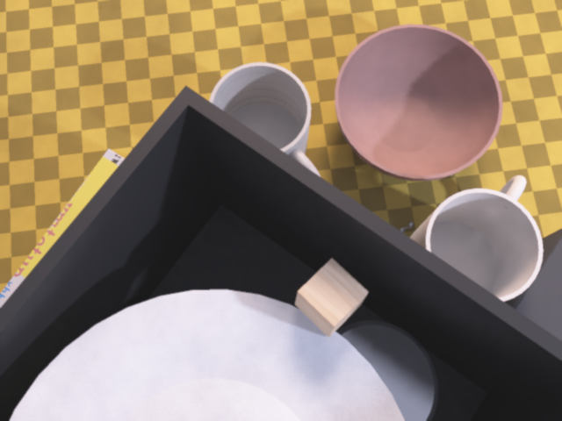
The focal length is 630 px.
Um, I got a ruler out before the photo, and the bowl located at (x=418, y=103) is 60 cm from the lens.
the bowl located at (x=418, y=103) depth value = 60 cm
